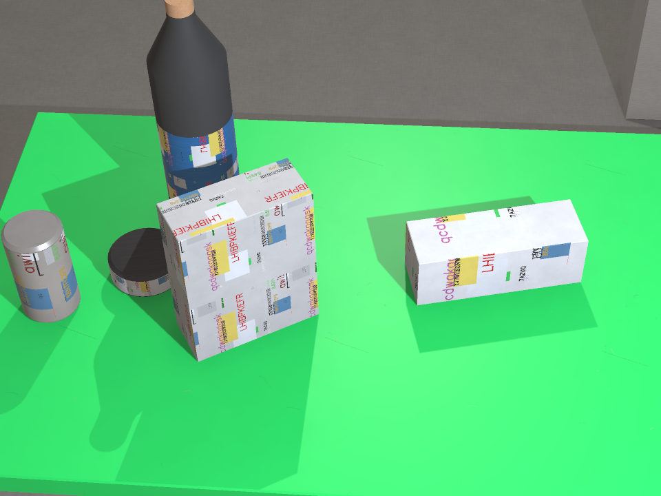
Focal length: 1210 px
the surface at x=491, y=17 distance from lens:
2.79 metres.
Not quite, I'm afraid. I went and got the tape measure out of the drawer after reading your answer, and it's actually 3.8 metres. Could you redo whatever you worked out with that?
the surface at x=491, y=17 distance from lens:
3.8 metres.
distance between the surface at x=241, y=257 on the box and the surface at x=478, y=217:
0.4 metres.
